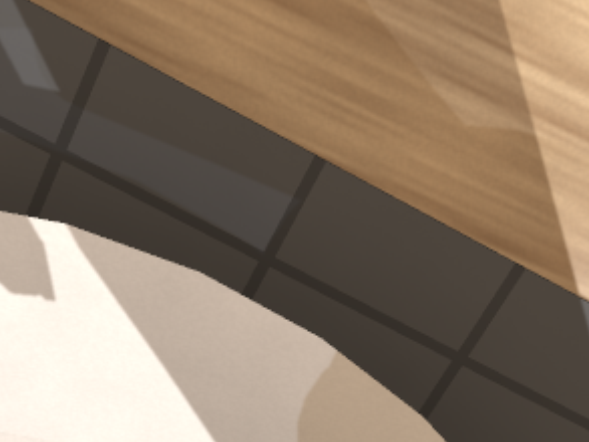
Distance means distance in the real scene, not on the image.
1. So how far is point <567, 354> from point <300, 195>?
roughly 5.5cm
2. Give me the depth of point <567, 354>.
roughly 15.5cm
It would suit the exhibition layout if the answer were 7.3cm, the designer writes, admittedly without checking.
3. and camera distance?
roughly 15.5cm
